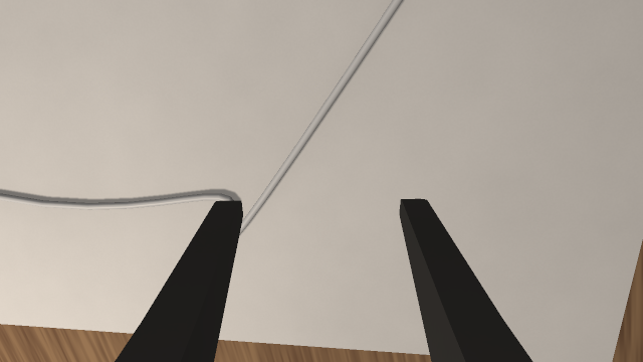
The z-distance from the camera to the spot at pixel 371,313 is 8 inches.
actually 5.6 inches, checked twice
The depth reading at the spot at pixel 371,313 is 5.6 inches.
